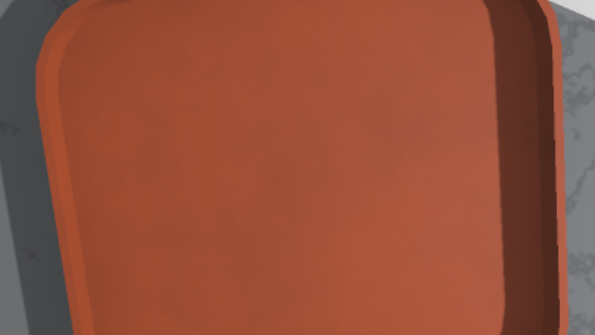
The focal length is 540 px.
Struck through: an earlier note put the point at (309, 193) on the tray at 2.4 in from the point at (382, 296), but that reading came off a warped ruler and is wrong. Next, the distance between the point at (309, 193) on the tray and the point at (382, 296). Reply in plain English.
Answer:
2.1 in or so.
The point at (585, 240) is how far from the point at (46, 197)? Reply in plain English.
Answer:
About 9 in.
